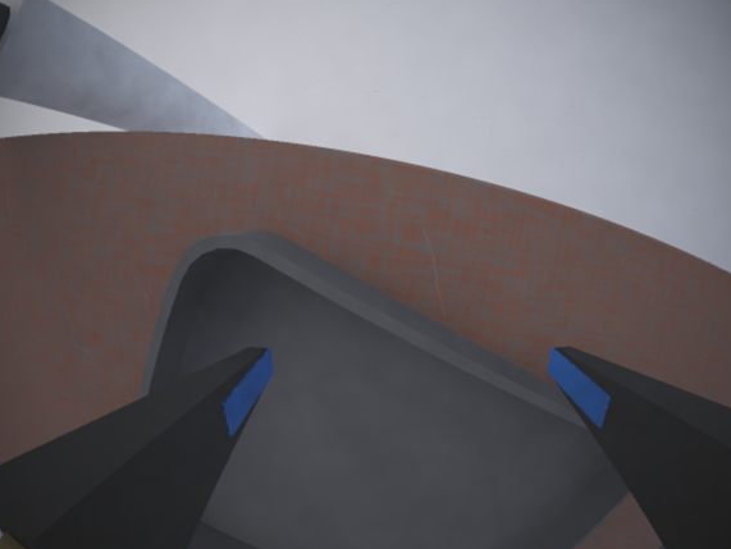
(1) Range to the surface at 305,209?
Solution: 134 mm
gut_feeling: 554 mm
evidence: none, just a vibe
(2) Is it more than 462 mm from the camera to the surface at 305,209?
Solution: no
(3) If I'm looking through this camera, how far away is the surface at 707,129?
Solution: 702 mm
